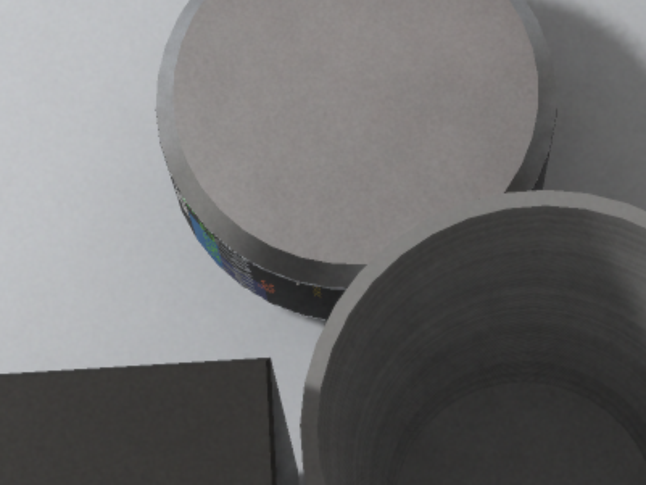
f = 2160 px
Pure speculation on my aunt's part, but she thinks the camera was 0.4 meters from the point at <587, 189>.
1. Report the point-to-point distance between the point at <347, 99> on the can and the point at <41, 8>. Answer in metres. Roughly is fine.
0.09
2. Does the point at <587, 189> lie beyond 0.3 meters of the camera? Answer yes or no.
yes
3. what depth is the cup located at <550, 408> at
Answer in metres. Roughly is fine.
0.46
